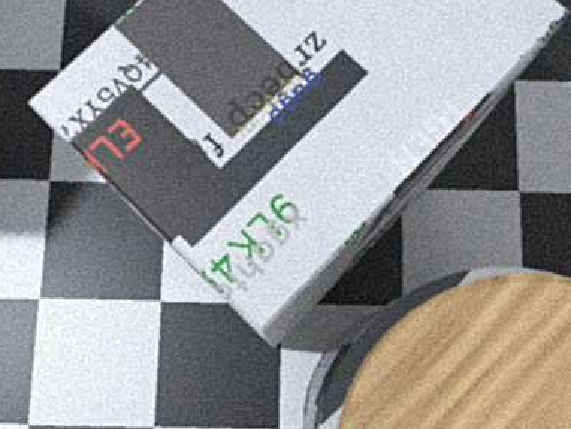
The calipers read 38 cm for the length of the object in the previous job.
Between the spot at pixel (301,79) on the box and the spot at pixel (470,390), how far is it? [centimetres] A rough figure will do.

7

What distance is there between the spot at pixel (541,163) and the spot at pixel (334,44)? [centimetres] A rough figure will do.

18

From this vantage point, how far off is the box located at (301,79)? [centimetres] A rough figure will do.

15

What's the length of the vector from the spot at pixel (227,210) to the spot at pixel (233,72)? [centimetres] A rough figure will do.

3

